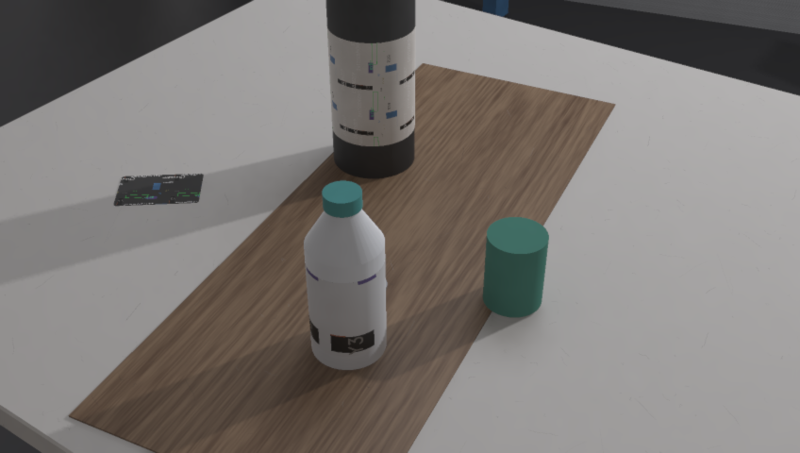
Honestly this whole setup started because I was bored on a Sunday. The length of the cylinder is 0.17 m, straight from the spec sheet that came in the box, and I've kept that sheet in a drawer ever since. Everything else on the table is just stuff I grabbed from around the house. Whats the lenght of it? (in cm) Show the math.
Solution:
Physical span ≈ 17.0 cm (given)
No estimate is needed, so the answer is 17.0 cm.
